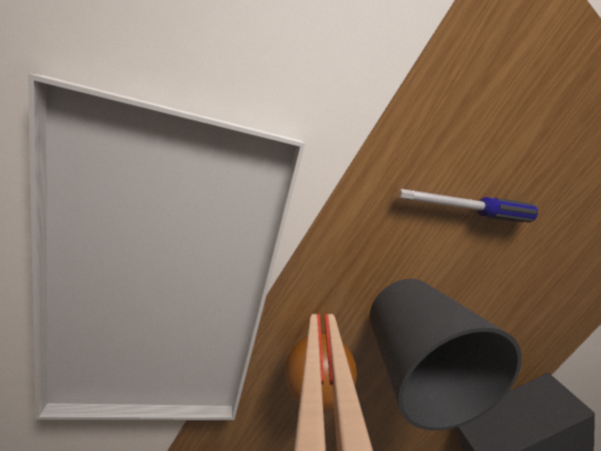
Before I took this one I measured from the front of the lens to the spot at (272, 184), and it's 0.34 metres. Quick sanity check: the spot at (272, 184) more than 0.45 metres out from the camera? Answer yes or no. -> No.
